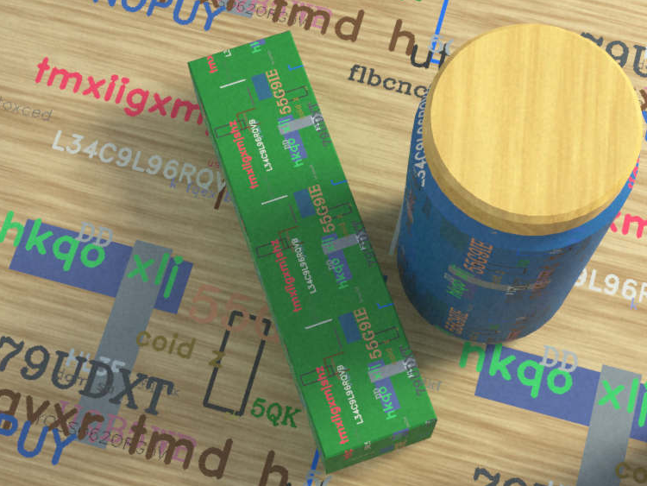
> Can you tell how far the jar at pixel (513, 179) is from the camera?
roughly 38.3 cm
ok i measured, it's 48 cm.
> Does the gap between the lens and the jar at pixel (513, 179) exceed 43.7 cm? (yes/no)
yes
